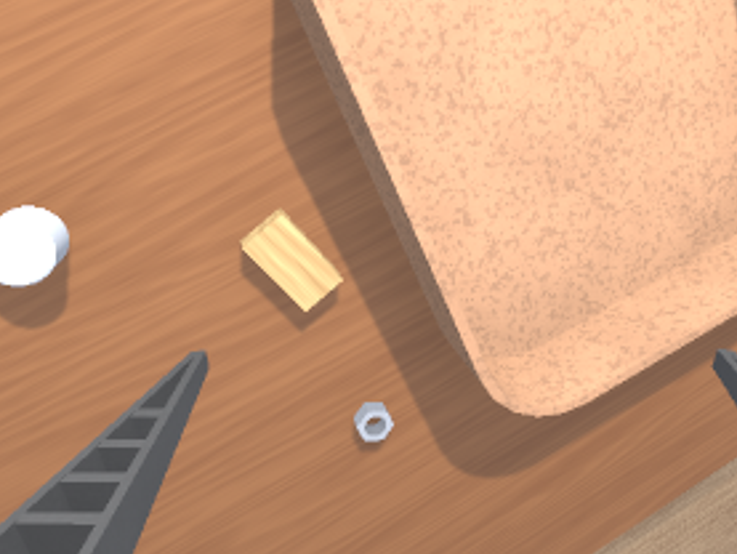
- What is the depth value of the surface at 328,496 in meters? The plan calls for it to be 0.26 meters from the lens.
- approx. 0.352 meters
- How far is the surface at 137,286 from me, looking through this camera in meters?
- approx. 0.28 meters
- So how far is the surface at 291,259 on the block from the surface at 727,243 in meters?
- approx. 0.283 meters
